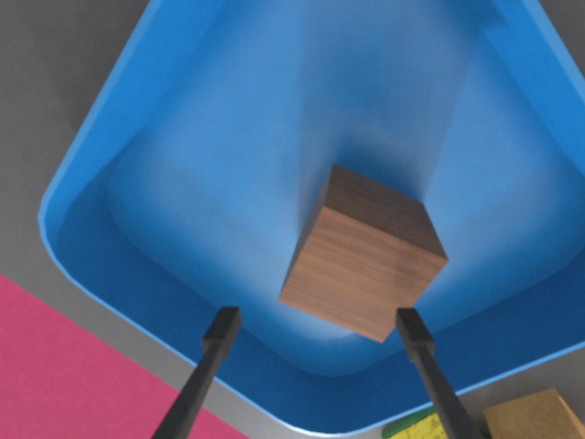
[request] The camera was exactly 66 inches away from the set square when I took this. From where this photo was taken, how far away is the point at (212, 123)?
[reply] 5.6 inches.
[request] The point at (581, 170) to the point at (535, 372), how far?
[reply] 5.4 inches.
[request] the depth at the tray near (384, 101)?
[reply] 4.9 inches.
